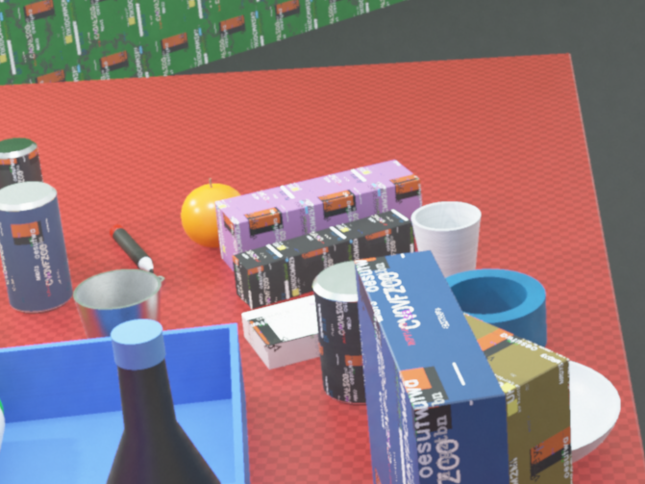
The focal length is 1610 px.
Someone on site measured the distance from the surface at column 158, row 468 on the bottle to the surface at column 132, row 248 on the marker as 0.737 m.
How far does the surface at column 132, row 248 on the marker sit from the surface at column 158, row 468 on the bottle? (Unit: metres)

0.737

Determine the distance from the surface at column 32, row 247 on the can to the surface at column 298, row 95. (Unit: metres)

0.603

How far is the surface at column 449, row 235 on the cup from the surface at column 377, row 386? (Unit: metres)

0.495

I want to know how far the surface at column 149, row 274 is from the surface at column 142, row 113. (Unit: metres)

0.644

